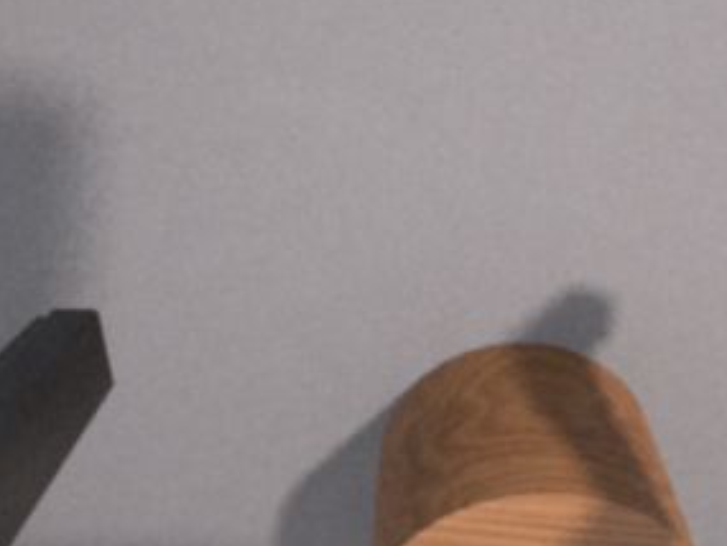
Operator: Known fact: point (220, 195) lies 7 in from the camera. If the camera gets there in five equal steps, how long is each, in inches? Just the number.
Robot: 1.4
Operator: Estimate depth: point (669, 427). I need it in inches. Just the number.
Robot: 7.7
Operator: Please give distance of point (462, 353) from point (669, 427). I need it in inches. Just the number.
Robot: 2.2
